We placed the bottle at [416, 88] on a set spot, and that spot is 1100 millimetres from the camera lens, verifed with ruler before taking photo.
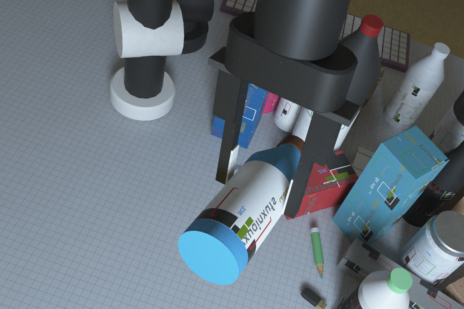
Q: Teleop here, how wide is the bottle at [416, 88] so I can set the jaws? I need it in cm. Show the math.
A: Distance ≈ 110.0 cm (your figure)
Endpoints: (404, 75), (433, 94)
Span in the image = sqrt((433 - 404)^2 + (94 - 75)^2) = 35 px
Focal length ≈ 540 px
Real span = distance * span in the image / focal length = 110.0 * 35 / 540 = 7.1 cm
